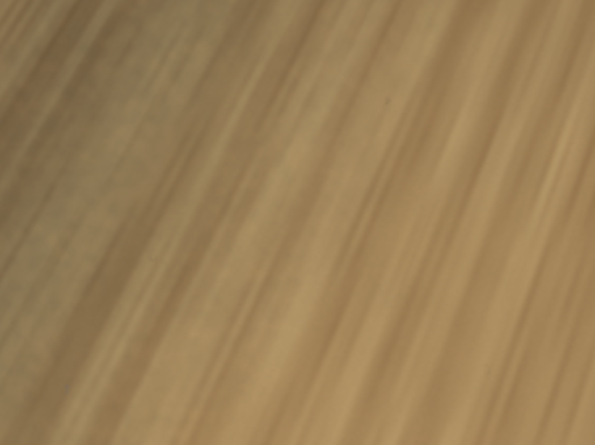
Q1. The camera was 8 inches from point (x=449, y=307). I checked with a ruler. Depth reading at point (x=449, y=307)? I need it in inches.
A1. 8 inches.

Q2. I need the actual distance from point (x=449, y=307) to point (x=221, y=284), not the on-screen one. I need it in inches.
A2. 2 inches.

